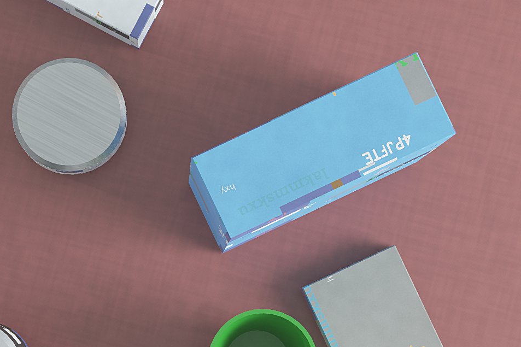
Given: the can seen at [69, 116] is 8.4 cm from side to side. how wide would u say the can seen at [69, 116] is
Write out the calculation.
Physical size ≈ 8.4 cm (your figure)
There's nothing to calculate: the width is 8.4 cm.
